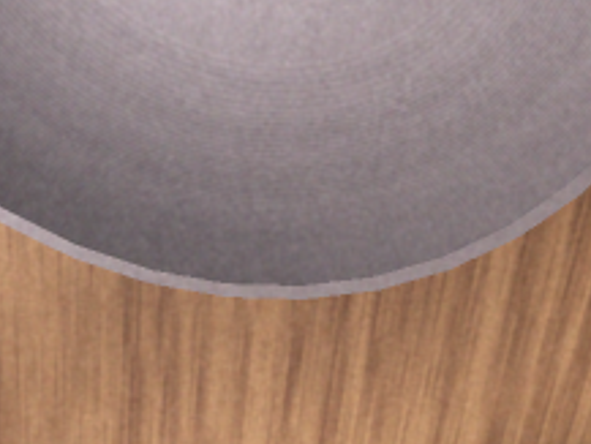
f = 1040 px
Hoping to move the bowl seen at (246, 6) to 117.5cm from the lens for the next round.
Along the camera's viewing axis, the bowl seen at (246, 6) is 21.1cm out.
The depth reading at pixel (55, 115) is 21.4cm.
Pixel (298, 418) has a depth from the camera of 25.8cm.
